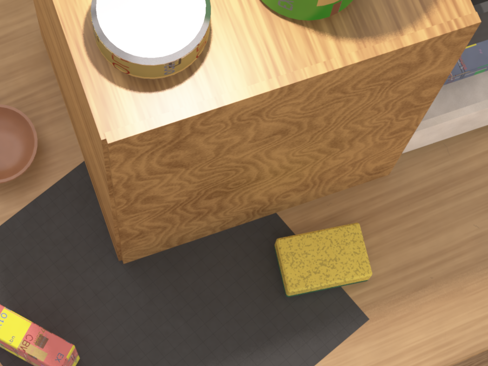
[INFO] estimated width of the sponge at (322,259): 5.8 cm
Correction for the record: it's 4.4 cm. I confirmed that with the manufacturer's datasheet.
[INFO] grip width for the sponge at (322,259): 4.4 cm
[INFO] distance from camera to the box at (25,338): 86.9 cm
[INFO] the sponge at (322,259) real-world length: 6.7 cm
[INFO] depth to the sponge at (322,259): 92.8 cm
